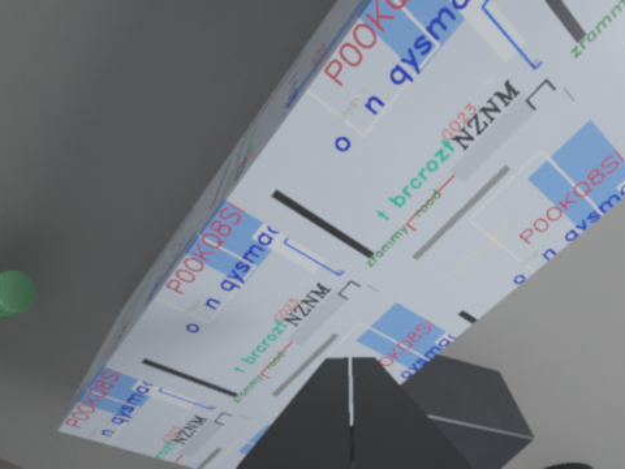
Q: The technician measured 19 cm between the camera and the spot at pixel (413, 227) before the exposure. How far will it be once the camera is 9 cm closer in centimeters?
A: 10 cm
